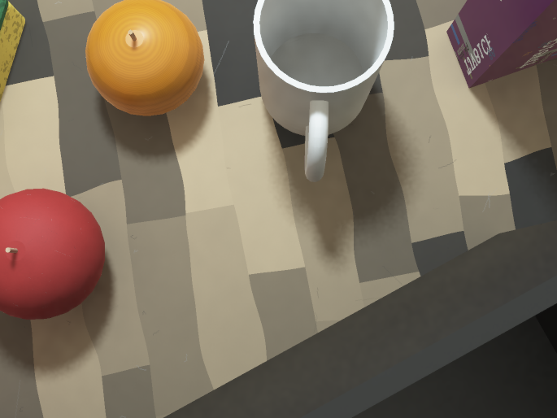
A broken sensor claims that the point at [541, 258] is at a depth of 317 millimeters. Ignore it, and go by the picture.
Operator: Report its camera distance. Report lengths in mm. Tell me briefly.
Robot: 253 millimeters, roughly.
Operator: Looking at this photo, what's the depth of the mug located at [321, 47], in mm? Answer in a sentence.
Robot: It's about 438 millimeters away.
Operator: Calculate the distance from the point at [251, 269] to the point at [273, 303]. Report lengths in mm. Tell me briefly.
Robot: Close to 25 millimeters.
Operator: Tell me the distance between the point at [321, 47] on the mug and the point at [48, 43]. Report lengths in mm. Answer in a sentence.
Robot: They're about 175 millimeters apart.
